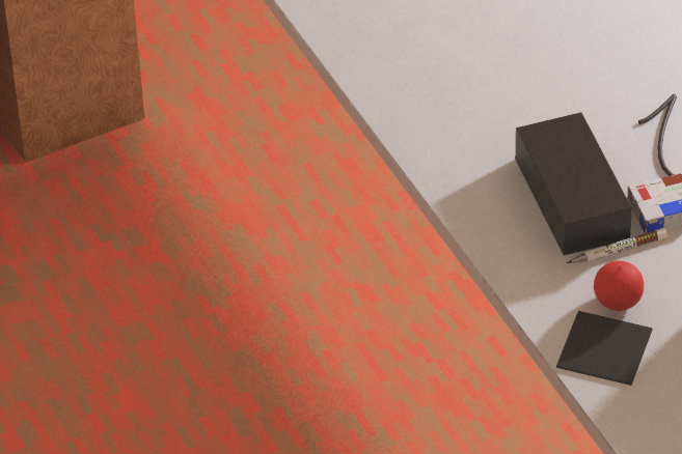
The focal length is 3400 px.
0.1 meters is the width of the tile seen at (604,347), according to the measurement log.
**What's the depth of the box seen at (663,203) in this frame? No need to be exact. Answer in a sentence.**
It's 4.5 meters away.

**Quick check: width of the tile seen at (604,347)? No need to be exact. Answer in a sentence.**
I'll go with the given 0.1 meters.

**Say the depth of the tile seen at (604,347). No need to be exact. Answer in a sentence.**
The camera is 4.4 meters from the tile seen at (604,347).

